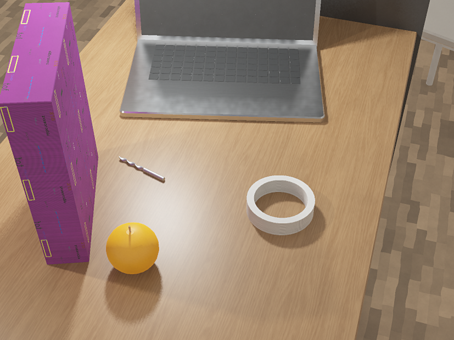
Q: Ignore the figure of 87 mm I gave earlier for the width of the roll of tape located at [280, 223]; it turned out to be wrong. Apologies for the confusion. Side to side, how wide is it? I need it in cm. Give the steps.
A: Distance ≈ 91.0 cm
Opposite edges: (246, 205), (314, 205)
Span in the image = 314 - 246 = 68 px
Focal length ≈ 650 px
Physical span = distance * span in the image / focal length = 91.0 * 68 / 650 = 9.5 cm
